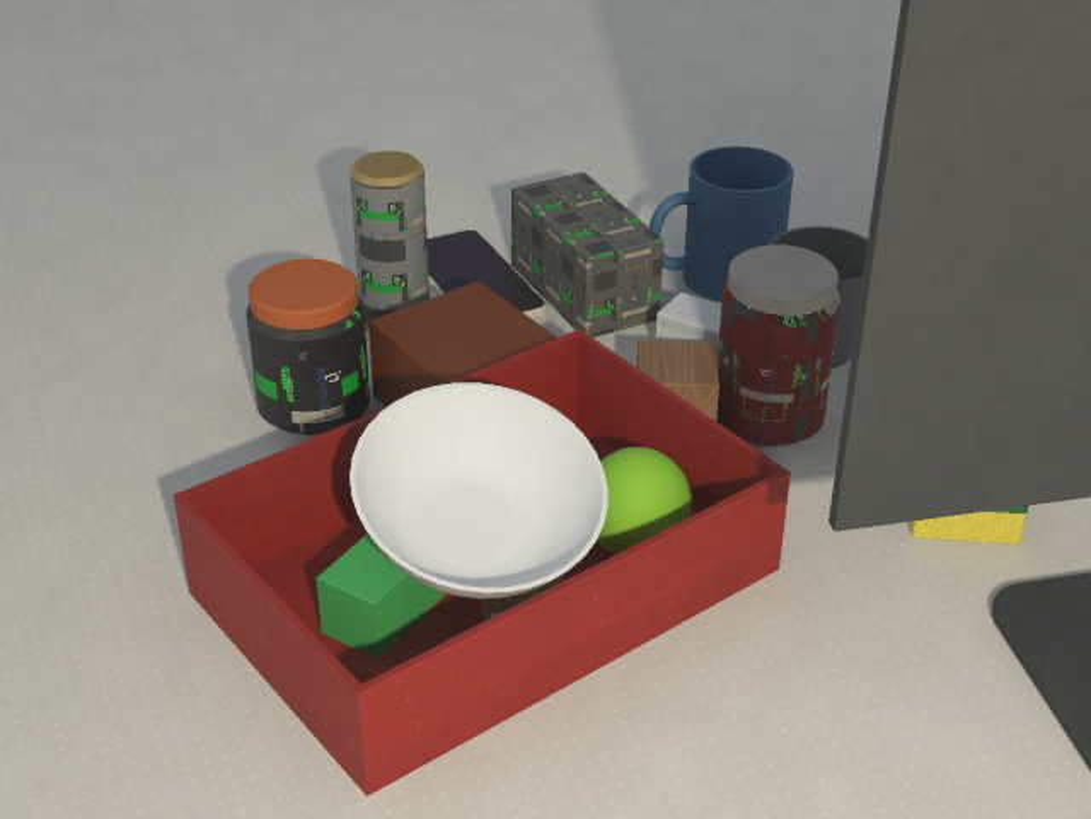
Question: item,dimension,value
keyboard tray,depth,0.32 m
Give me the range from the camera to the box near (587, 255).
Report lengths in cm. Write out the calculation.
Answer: Real span ≈ 9.3 cm
Edge pixels: (542, 294), (628, 210)
Span in the image = √((628 - 542)² + (294 - 210)²) = 120 px
Focal length ≈ 1580 px
Distance from the camera = focal length × real span / span in the image = 1580 × 9.3 / 120 = 122.5 cm
